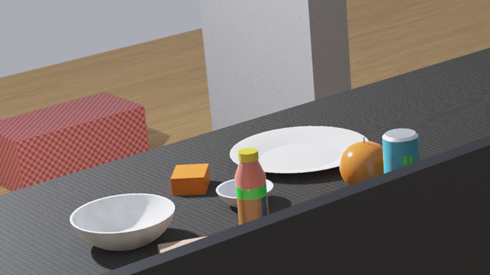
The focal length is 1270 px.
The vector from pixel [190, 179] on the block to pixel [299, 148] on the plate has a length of 0.26 m.
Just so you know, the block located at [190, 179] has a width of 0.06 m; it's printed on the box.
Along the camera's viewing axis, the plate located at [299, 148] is 2.11 m out.
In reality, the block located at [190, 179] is 0.06 m wide.
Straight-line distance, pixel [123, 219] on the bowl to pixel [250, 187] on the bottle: 0.21 m.
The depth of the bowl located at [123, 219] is 1.84 m.
